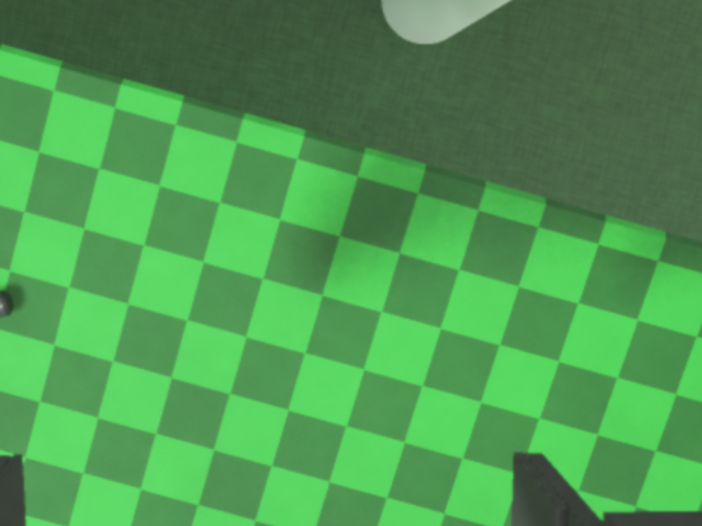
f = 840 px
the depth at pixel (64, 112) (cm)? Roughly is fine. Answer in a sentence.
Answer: In camera coordinates, pixel (64, 112) has a depth of 24 cm.
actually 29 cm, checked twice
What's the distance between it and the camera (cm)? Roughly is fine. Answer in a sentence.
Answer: Along the camera's viewing axis, pixel (64, 112) is 29 cm out.
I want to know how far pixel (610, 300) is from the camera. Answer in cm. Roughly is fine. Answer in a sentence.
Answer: The z-distance from the camera to pixel (610, 300) is 32 cm.
